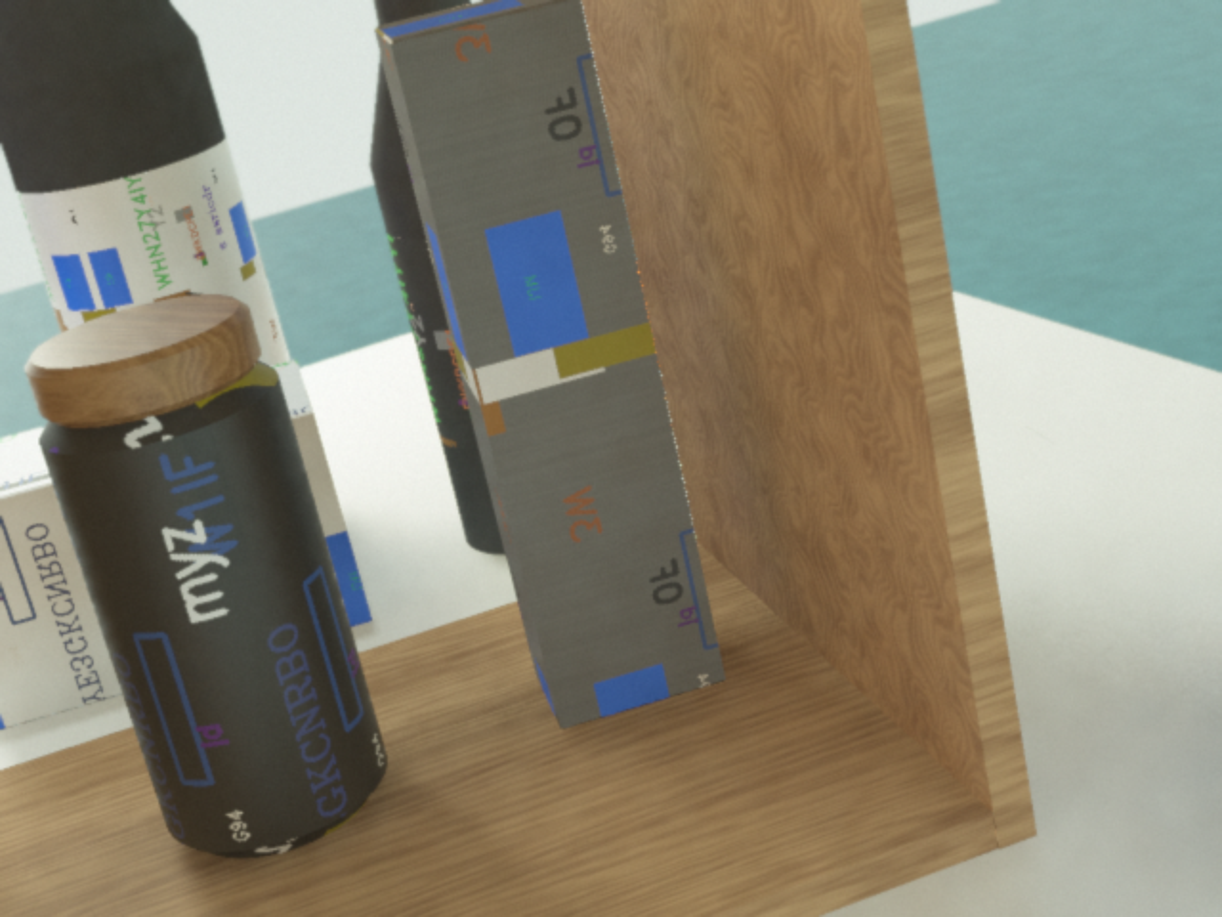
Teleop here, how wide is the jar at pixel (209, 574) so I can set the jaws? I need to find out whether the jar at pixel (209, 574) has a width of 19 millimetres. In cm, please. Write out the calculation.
Distance ≈ 48.0 cm
Opposite edges: (96, 616), (324, 540)
Size in pixels = √((324 - 96)² + (616 - 540)²) = 240 px
Focal length ≈ 1940 px
Real size = distance × size in pixels / focal length = 48.0 × 240 / 1940 = 5.9 cm
